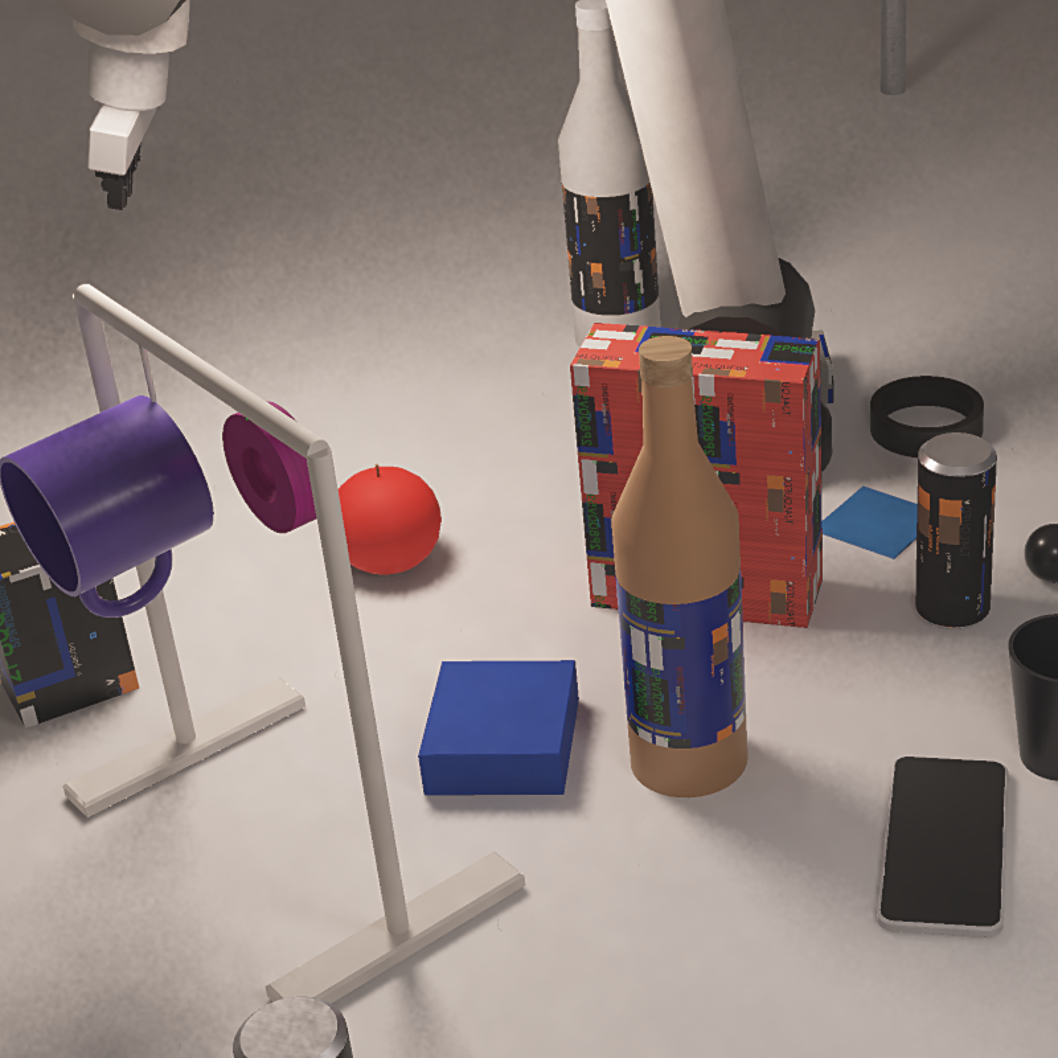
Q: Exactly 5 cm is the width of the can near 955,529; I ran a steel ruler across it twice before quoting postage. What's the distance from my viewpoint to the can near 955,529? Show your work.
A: Actual span = 5.0 cm (given)
Edges: (916, 530), (991, 531)
Apparent span = sqrt((991 - 916)^2 + (531 - 530)^2) = 75 px
Focal length: about 2070 px
Distance = focal length * actual span / apparent span = 2070 * 5.0 / 75 = 138.0 cm
